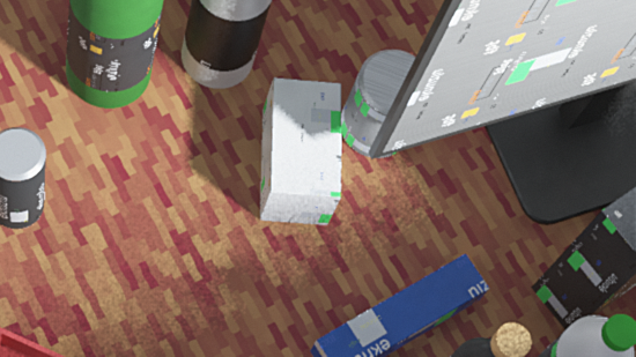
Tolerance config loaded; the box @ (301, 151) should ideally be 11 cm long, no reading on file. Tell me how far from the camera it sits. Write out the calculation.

Real span: about 14.1 cm
Edge pixels: (299, 222), (303, 82)
Apparent span = sqrt((303 - 299)^2 + (222 - 82)^2) = 140 px
Focal length: about 1550 px
Distance from the camera = focal length * real span / apparent span = 1550 * 14.1 / 140 = 156.1 cm
